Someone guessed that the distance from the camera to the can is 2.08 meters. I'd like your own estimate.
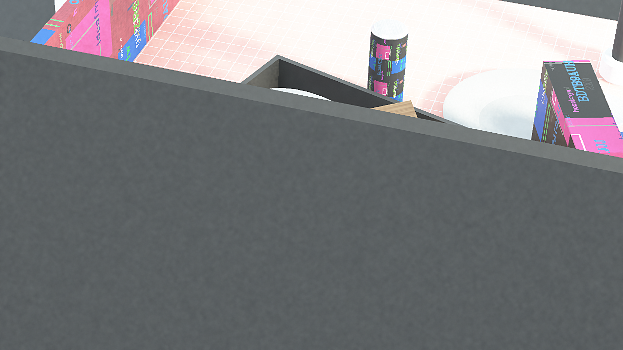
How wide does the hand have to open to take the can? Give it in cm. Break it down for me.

Distance from the camera ≈ 199.4 cm
Endpoints: (369, 58), (405, 61)
Apparent size = √((405 - 369)² + (61 - 58)²) = 36 px
Focal length ≈ 1400 px
Physical size = distance from the camera · apparent size / focal length = 199.4 · 36 / 1400 = 5.1 cm
